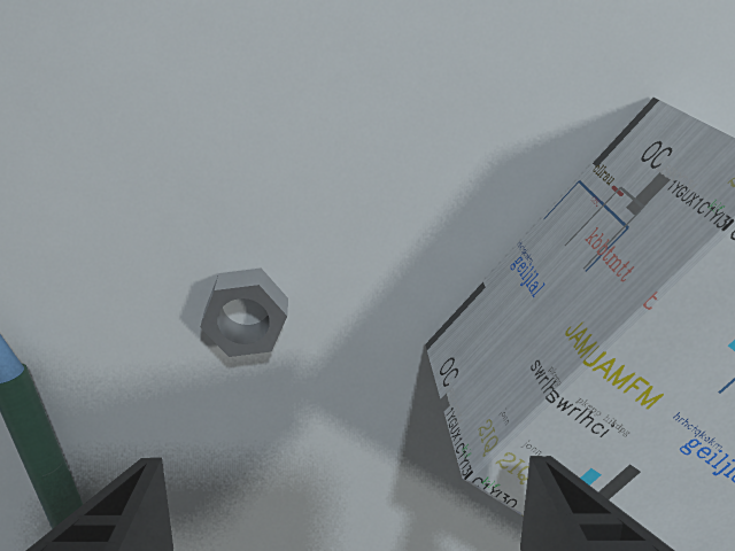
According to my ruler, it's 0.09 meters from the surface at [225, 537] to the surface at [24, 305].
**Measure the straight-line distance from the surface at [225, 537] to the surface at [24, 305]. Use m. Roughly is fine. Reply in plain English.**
The surface at [225, 537] and the surface at [24, 305] are 0.09 meters apart.

